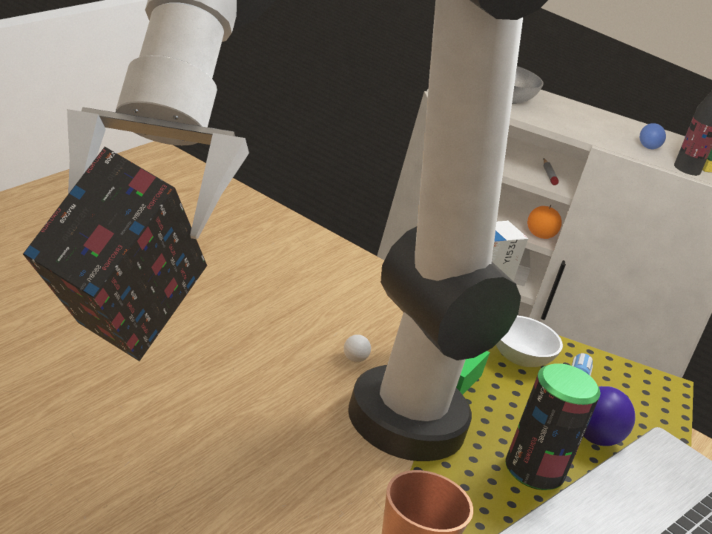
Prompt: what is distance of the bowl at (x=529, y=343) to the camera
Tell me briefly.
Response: Approximately 1.52 m.

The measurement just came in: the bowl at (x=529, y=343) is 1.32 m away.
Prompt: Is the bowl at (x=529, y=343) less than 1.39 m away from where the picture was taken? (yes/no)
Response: yes

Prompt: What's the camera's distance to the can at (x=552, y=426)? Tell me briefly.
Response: The camera is 1.08 m from the can at (x=552, y=426).

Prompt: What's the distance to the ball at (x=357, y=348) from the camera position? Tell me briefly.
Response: That's 1.2 m.

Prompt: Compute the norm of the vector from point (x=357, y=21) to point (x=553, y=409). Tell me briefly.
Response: 3.55 m

